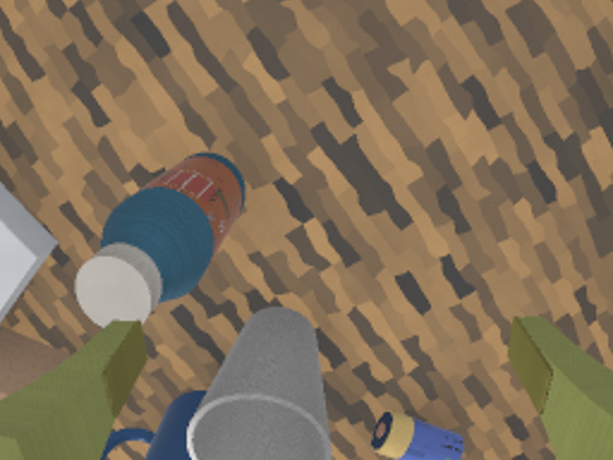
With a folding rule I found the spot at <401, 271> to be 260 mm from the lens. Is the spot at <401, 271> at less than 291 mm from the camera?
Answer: Yes.
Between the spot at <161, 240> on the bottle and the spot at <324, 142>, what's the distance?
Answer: 111 mm.
